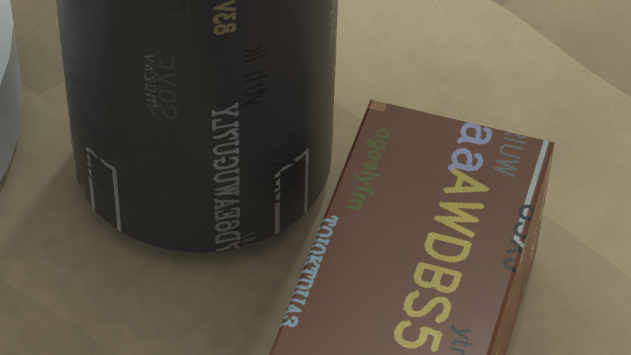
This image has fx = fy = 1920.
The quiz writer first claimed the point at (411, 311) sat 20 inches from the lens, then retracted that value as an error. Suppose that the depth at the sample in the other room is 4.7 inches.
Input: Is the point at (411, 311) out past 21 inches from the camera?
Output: No.
